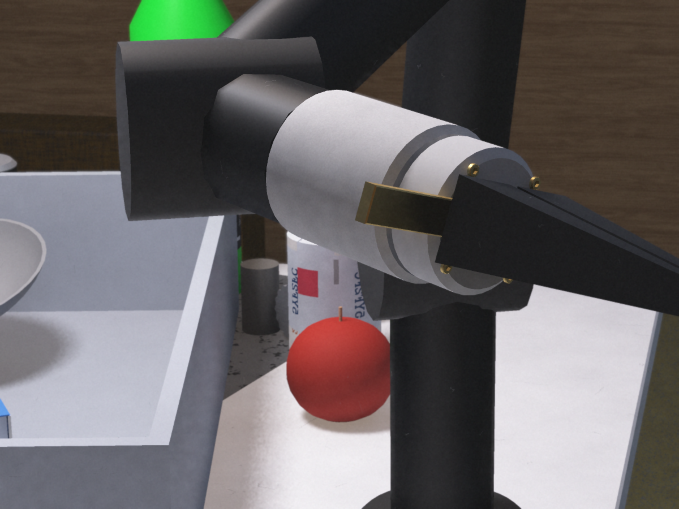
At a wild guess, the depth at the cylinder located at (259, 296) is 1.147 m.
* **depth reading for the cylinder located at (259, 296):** 1.461 m
